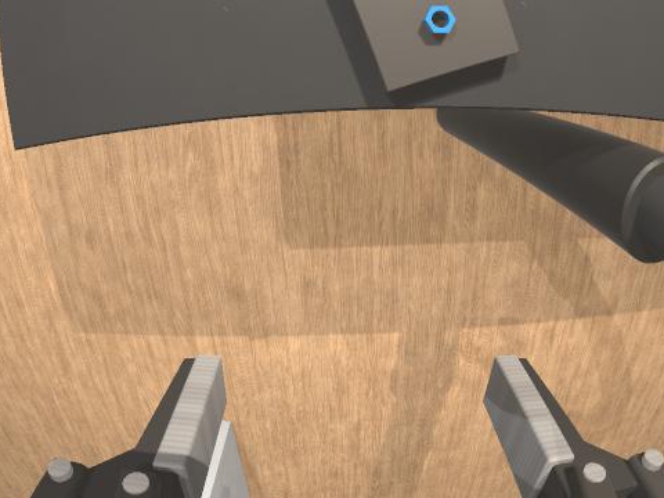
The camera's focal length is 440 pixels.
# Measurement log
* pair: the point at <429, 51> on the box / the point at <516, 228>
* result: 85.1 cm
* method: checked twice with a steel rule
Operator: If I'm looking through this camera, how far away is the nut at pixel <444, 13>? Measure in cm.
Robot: 23
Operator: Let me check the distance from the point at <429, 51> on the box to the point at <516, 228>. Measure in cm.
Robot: 85.1
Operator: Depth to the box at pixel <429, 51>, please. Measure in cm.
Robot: 24.5
